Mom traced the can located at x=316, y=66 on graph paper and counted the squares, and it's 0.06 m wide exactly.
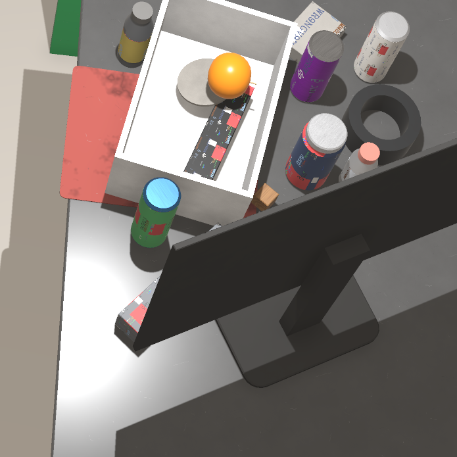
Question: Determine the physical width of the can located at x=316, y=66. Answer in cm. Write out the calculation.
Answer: Actual size = 6.0 cm, as given
Answer: 6.0 cm
